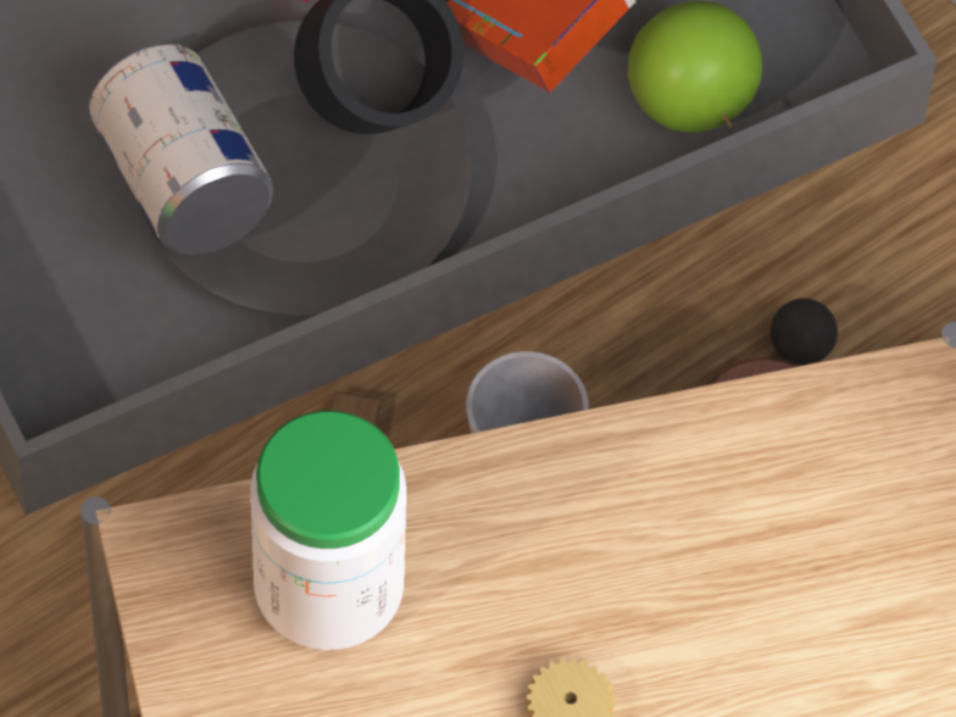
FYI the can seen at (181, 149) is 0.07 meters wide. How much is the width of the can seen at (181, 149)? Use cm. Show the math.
Real span ≈ 7.0 cm (as stated)
No estimate is needed, so the answer is 7.0 cm.
